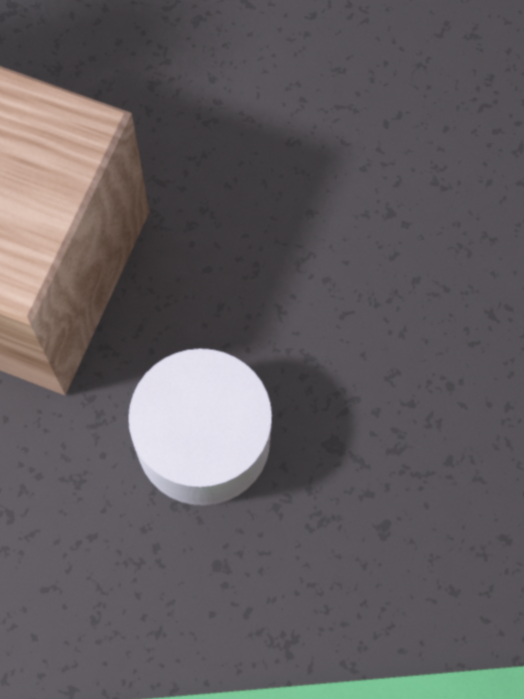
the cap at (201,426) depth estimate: 320 mm
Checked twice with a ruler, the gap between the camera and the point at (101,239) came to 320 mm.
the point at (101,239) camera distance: 320 mm
